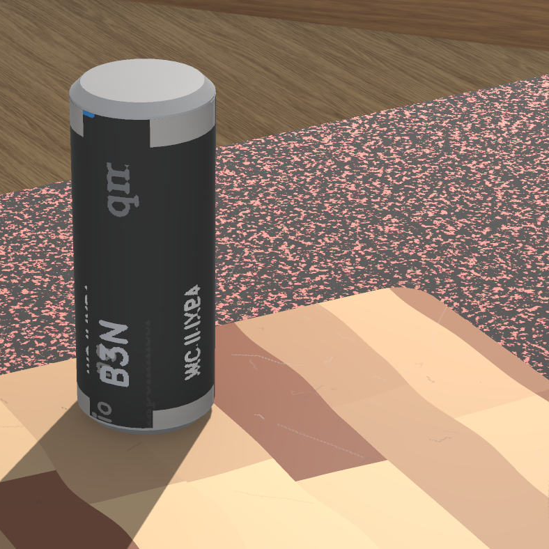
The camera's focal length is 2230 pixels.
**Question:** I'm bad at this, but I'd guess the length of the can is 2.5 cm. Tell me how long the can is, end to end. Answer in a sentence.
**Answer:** Along its longest axis, the can measures 14 cm.

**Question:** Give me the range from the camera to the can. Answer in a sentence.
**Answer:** Seen from the camera, the can lies at a depth of 80.3 cm.

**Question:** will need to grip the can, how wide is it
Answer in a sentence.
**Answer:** Width-wise, the can comes in at 5.2 cm.

